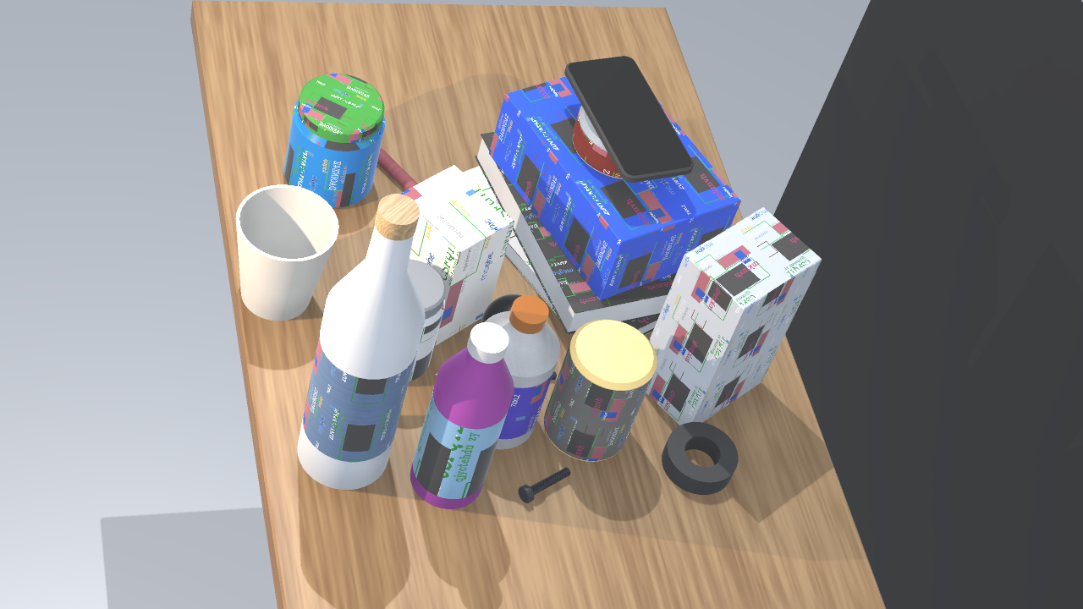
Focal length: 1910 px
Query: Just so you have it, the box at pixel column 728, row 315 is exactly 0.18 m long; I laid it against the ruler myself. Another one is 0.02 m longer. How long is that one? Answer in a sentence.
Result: Going by the figure you gave, it's 0.2 m.
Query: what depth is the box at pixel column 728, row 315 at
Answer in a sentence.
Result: The camera is 1.4 m from the box at pixel column 728, row 315.
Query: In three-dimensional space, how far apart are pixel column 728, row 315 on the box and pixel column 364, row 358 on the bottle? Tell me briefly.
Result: 0.29 m
